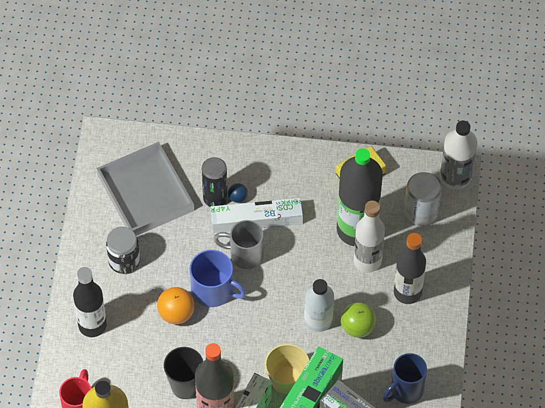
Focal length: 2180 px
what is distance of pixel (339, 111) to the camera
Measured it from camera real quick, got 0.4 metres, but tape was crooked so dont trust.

roughly 5.87 metres

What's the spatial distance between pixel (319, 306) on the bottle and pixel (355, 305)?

roughly 0.1 metres

